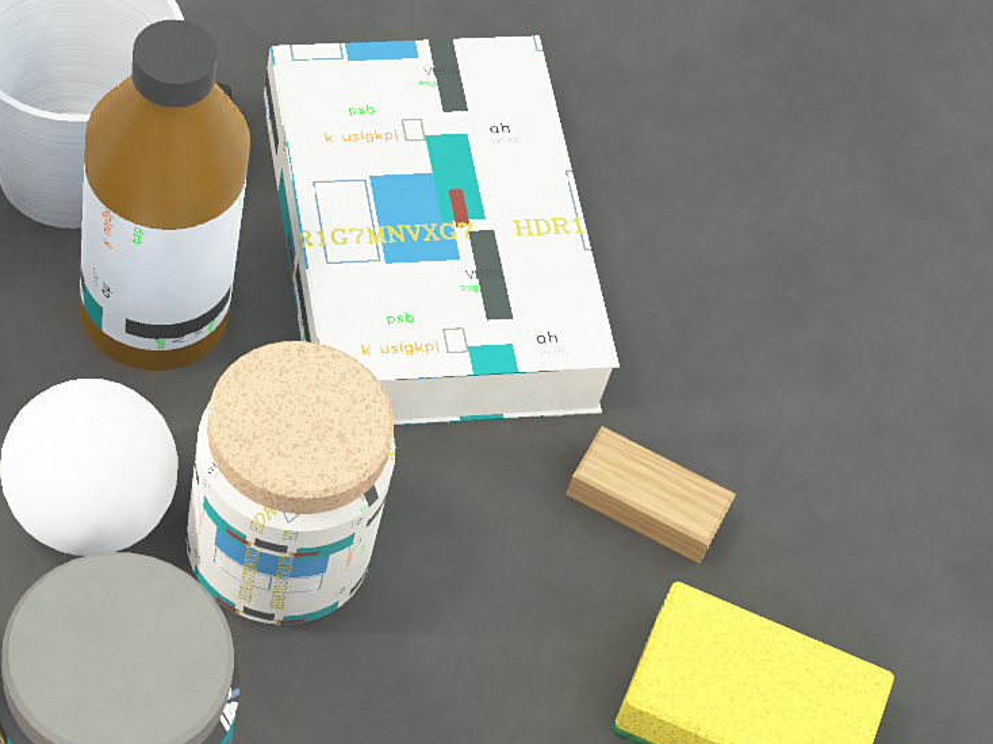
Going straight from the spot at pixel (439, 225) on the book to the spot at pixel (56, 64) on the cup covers 0.177 metres.
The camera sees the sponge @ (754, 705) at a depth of 0.86 metres.
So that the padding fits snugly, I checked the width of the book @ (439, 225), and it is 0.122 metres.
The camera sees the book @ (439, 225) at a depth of 0.961 metres.
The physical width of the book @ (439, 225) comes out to 0.122 metres.
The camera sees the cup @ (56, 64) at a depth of 0.995 metres.
